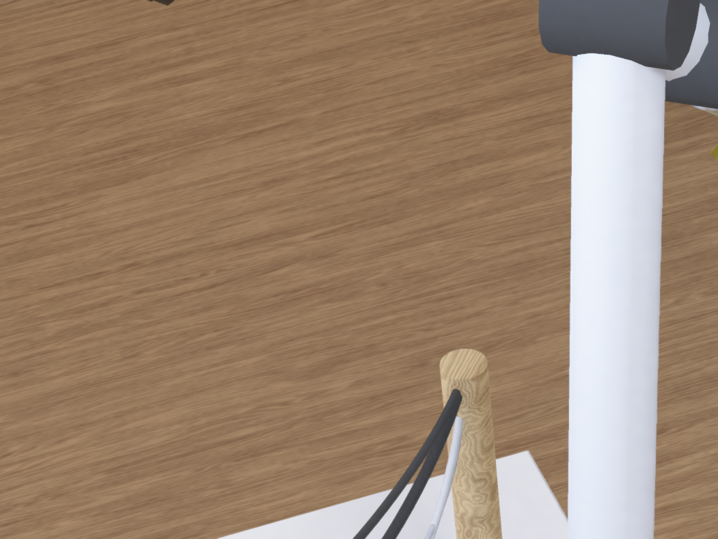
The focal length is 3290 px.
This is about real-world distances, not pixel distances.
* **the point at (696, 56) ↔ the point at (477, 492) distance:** 0.49 m.
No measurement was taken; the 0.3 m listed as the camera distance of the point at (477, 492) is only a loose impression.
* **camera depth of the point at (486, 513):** 2.05 m.
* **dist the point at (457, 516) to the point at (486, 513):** 0.02 m.
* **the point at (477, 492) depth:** 2.03 m.
